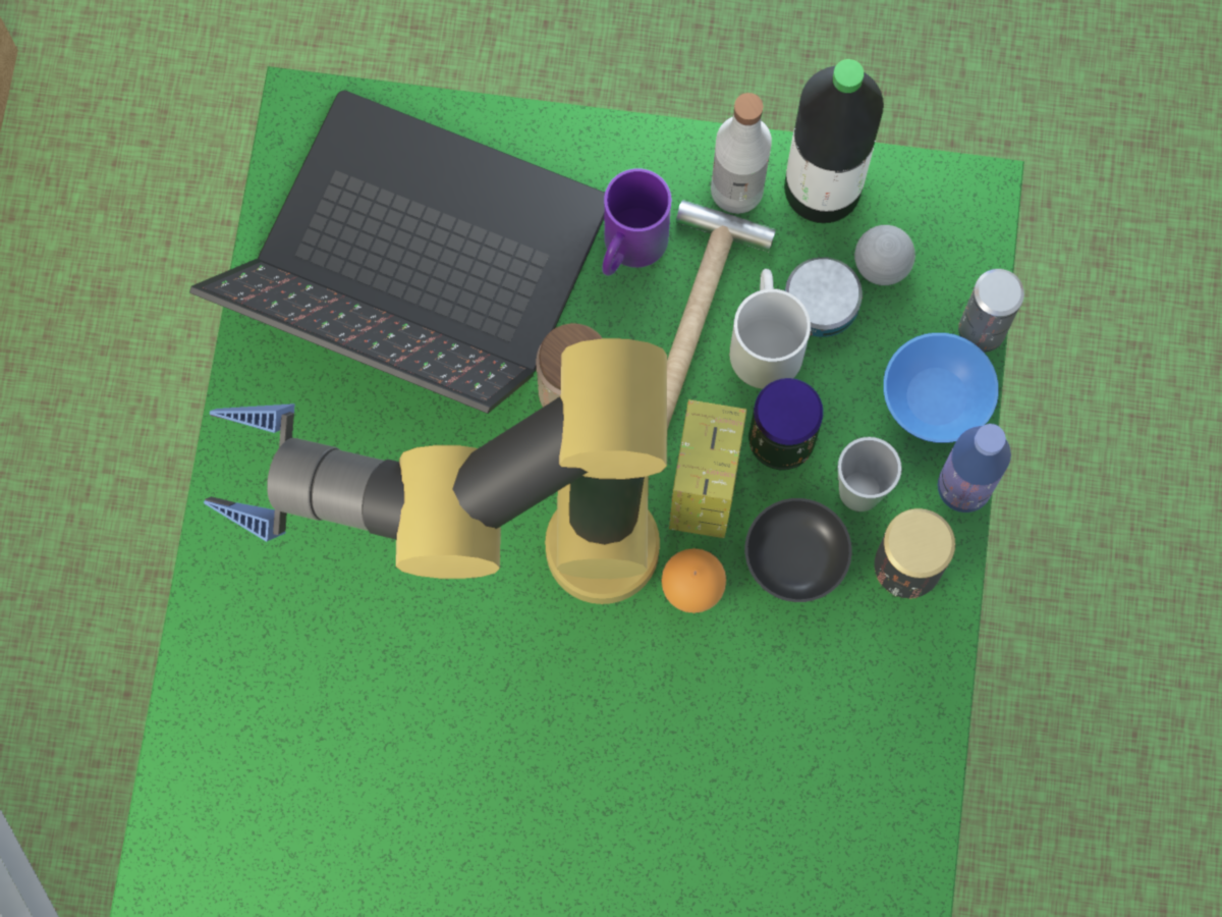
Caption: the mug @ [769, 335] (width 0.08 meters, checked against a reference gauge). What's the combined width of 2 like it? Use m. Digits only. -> 0.16
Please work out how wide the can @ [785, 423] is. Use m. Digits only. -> 0.07
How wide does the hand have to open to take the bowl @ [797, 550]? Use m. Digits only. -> 0.11
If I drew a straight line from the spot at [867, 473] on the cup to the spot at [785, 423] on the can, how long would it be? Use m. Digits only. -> 0.14
